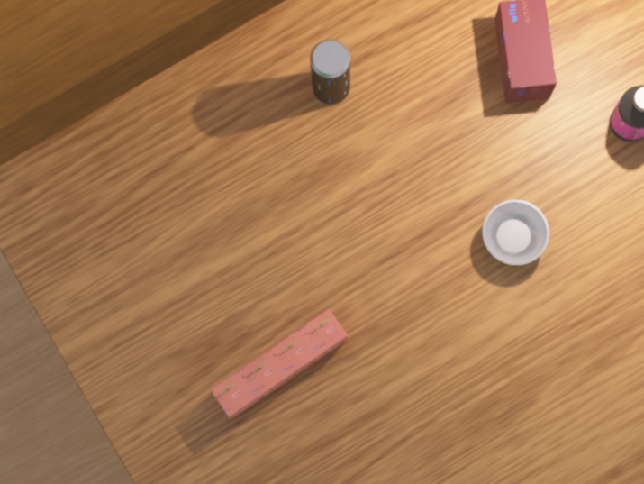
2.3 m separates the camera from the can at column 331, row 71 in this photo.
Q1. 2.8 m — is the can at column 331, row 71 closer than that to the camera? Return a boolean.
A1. true

